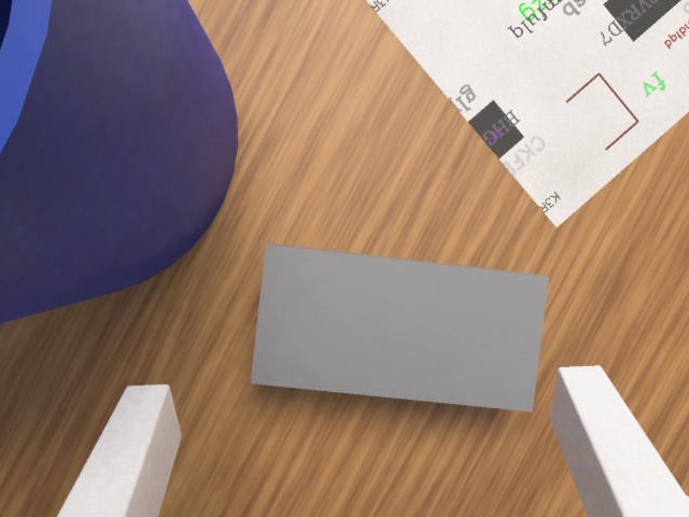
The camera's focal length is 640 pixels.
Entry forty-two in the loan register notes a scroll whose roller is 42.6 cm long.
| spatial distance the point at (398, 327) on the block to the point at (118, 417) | 7.1 cm |
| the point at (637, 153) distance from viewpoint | 16.6 cm |
